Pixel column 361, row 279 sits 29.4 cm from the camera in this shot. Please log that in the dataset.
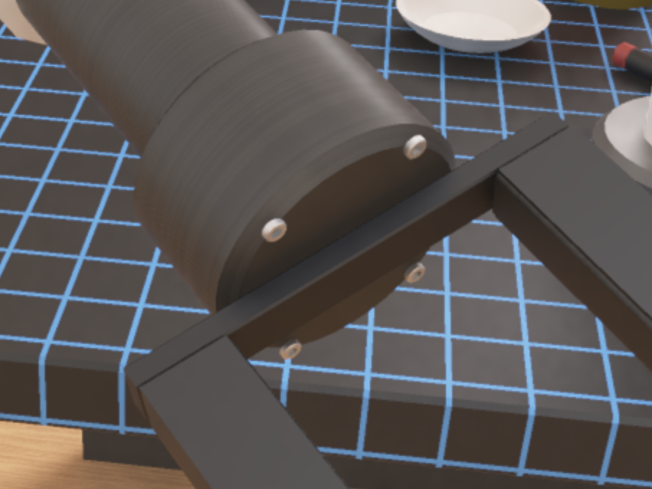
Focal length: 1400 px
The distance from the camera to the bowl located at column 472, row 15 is 73.5 cm.
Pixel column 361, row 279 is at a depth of 29.4 cm.
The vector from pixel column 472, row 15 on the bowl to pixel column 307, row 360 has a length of 31.7 cm.
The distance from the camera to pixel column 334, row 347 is 48.1 cm.
